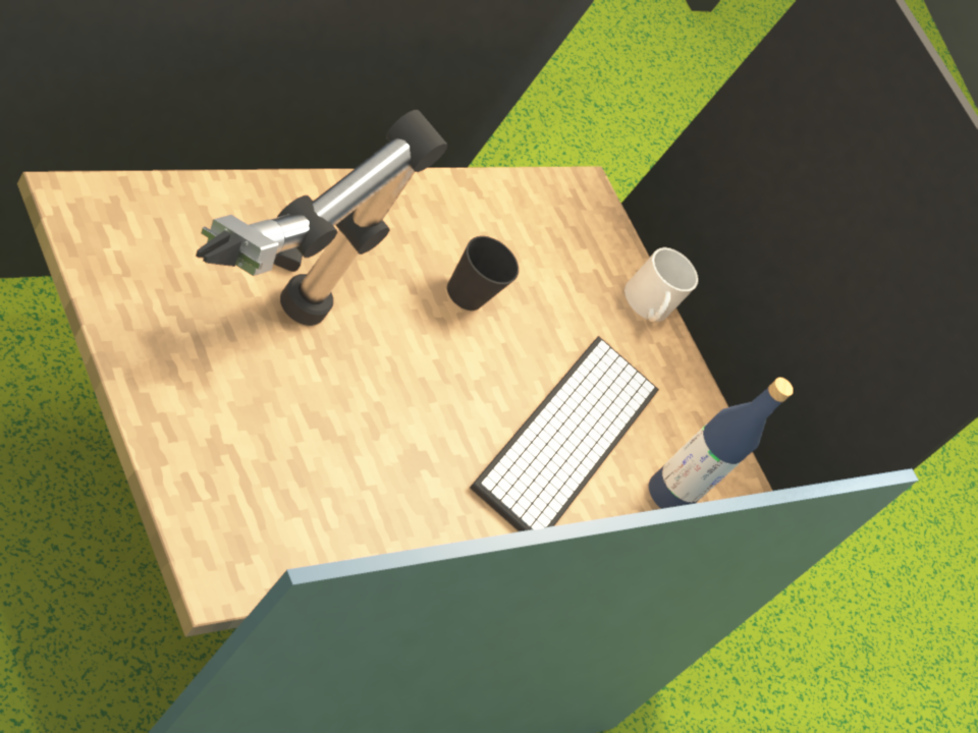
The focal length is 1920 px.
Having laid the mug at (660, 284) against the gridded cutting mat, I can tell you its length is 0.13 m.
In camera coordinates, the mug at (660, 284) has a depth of 3.26 m.
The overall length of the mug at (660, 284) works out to 0.13 m.
